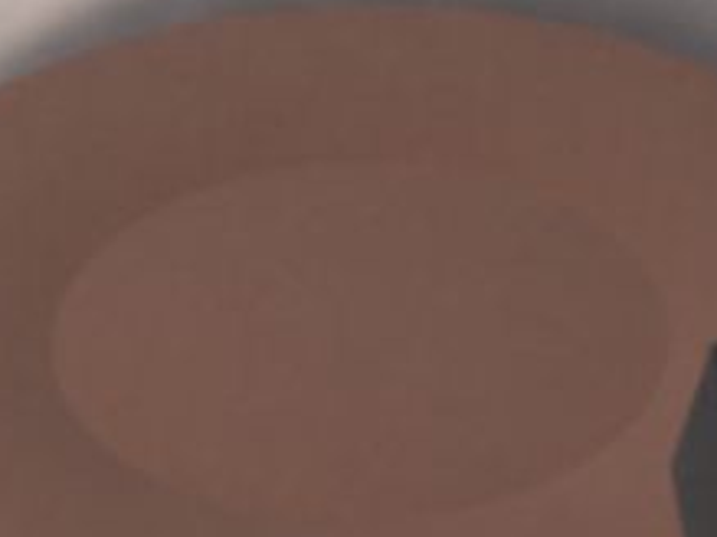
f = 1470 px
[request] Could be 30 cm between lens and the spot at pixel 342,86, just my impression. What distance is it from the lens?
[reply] 22.8 cm
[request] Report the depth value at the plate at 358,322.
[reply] 28.9 cm
